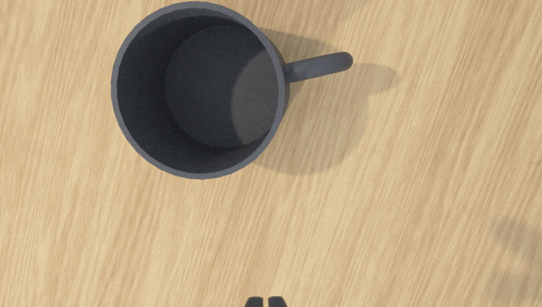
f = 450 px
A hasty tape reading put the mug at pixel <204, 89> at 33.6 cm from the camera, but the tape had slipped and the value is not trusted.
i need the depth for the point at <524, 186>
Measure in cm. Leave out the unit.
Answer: 29
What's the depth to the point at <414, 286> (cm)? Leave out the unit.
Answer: 30.7
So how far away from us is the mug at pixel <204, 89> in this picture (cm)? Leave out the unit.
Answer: 28.9
